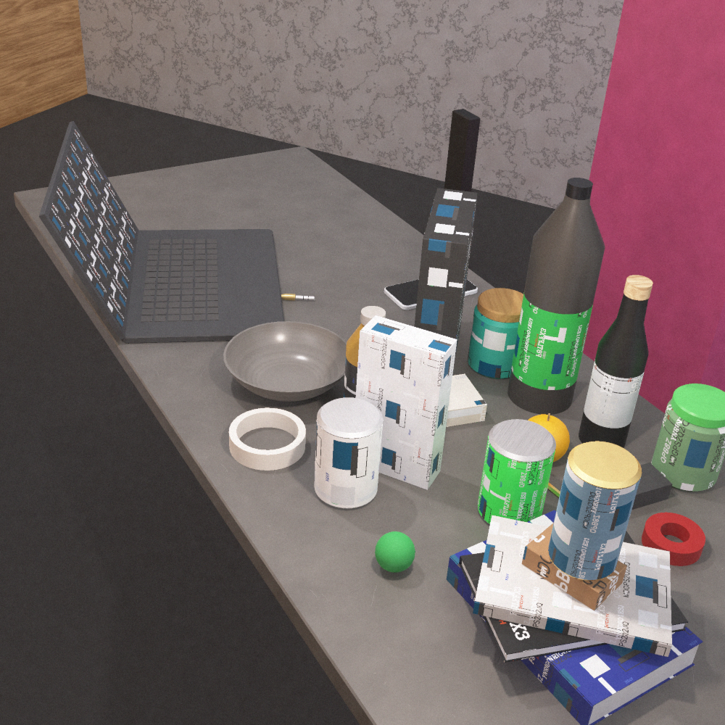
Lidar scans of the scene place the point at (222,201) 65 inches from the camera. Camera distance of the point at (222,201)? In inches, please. 65 inches.
